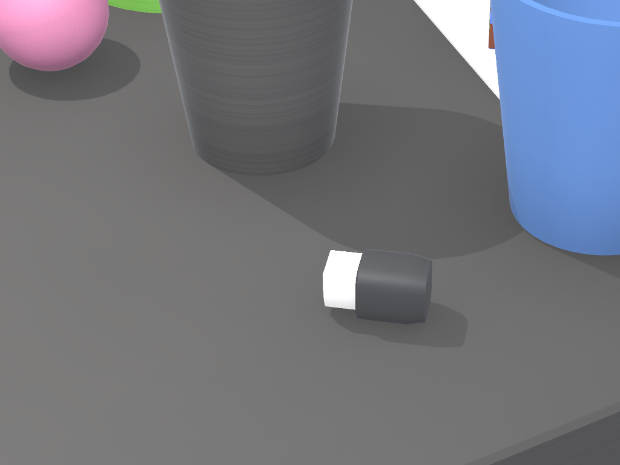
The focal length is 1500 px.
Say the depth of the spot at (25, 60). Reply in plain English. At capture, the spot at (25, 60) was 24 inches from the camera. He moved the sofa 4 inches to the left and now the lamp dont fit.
The z-distance from the camera to the spot at (25, 60) is 24 inches.
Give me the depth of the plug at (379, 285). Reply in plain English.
Along the camera's viewing axis, the plug at (379, 285) is 19 inches out.
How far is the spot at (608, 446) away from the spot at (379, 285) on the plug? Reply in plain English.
The 3D distance between the spot at (379, 285) on the plug and the spot at (608, 446) comes to 3.4 inches.
